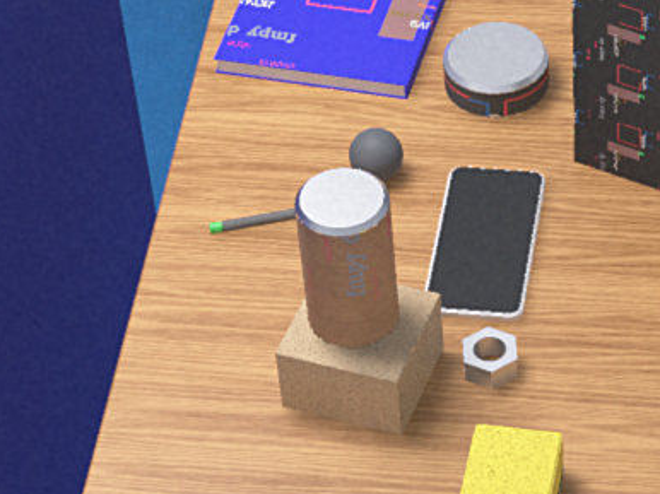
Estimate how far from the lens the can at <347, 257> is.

6.2ft

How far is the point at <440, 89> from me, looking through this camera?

7.3ft

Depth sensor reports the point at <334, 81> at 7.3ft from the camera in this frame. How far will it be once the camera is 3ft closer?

4.3ft

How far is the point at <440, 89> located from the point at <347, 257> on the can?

1.2ft

